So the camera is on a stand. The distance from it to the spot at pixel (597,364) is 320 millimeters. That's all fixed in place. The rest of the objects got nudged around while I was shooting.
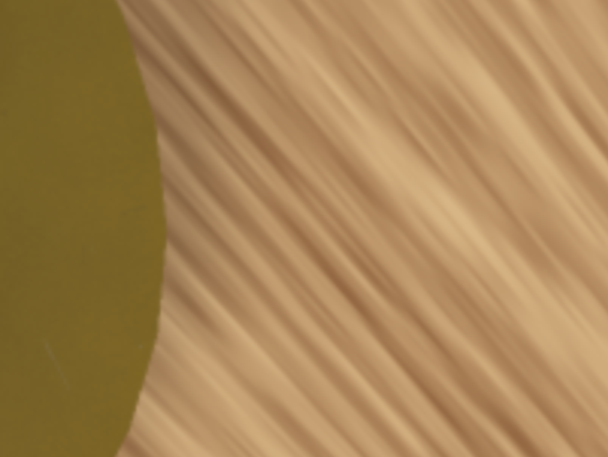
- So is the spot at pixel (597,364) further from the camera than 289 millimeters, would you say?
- Yes.
